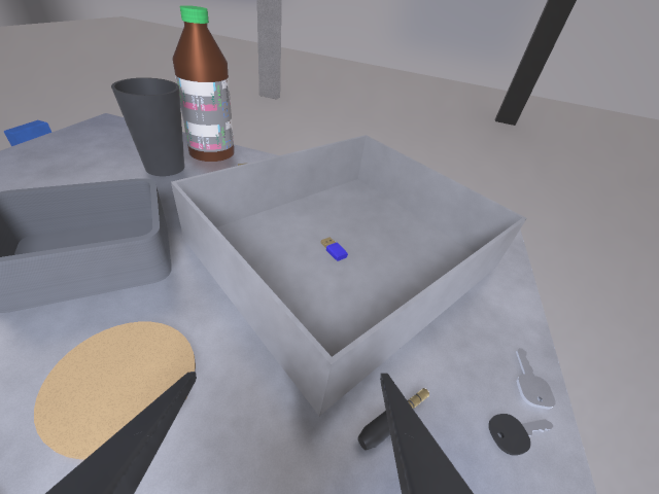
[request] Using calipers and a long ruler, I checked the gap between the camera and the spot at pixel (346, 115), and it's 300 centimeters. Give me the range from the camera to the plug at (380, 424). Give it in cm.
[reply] It's 23.7 centimeters away.
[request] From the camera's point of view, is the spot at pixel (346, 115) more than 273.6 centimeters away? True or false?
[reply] True.
